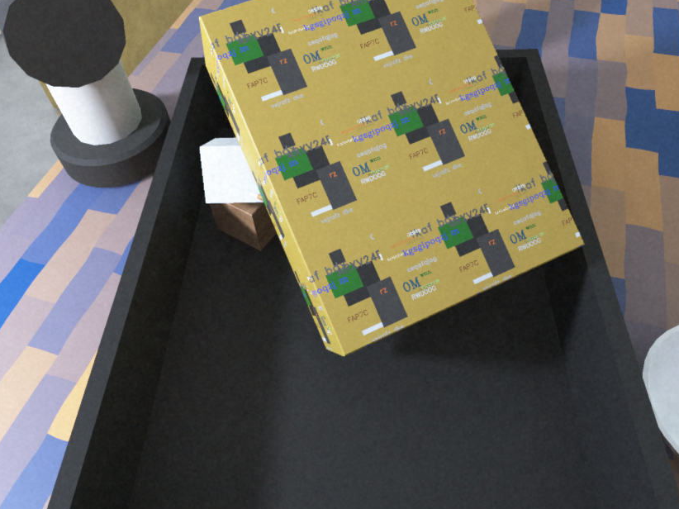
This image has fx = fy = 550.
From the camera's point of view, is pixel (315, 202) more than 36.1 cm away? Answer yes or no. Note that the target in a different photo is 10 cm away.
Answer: no
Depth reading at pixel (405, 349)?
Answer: Roughly 39 cm.
